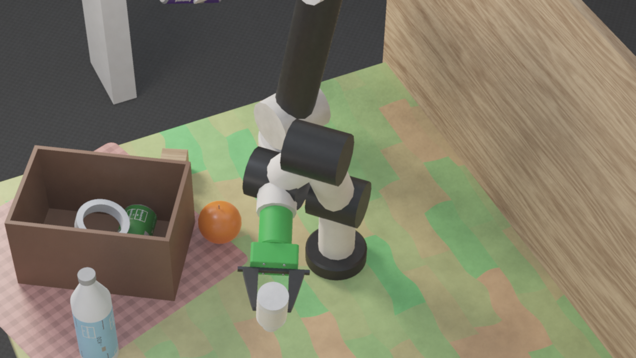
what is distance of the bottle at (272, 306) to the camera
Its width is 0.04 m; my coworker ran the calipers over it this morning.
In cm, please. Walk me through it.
Real size ≈ 4.0 cm, as given
Endpoints: (257, 305), (287, 308)
Size in pixels = √((287 − 257)² + (308 − 305)²) = 30 px
Focal length ≈ 1350 px
Depth = focal length × real size / size in pixels = 1350 × 4.0 / 30 = 180.0 cm
